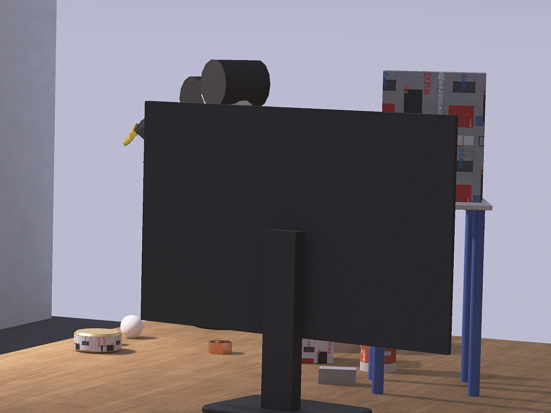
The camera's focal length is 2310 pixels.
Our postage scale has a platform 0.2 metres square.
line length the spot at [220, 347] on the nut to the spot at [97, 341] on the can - 0.22 metres
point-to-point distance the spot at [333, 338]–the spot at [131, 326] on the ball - 0.91 metres
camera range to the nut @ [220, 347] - 4.1 metres
